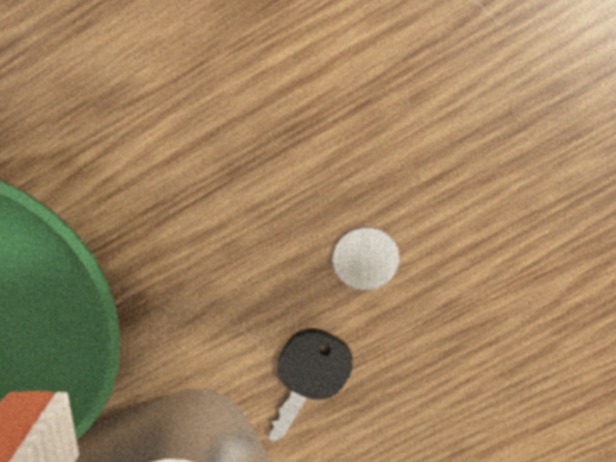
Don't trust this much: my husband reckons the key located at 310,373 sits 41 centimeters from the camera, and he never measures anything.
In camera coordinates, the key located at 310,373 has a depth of 20.6 centimeters.
